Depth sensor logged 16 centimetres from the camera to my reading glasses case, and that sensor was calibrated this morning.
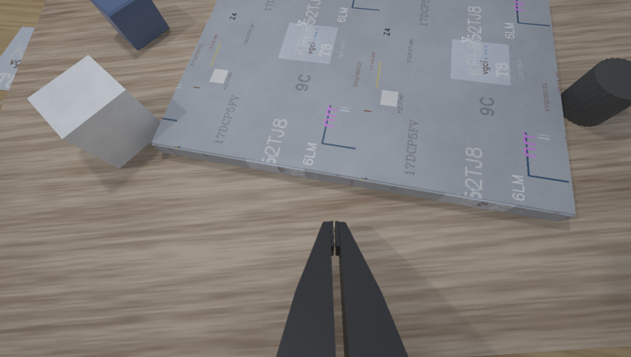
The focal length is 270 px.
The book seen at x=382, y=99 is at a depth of 17 centimetres.
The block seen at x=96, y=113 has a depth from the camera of 15 centimetres.
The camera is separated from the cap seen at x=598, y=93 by 15 centimetres.
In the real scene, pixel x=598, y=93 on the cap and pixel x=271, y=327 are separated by 23 centimetres, point to point.
